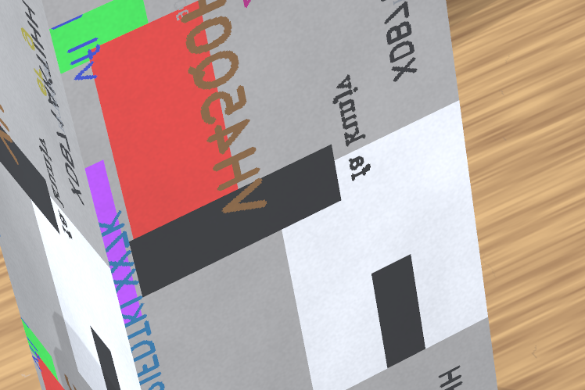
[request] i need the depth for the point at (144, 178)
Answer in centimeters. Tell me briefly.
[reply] 48.6 centimeters, roughly.
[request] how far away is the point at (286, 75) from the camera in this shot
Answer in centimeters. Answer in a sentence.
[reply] The point at (286, 75) sits about 49 centimeters away.
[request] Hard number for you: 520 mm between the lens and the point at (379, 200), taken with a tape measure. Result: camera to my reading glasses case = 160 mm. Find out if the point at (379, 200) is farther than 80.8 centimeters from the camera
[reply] no
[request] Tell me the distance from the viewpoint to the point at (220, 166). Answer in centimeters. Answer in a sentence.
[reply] That's 49.5 centimeters.
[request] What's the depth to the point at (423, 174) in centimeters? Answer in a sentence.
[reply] It's 52.2 centimeters away.
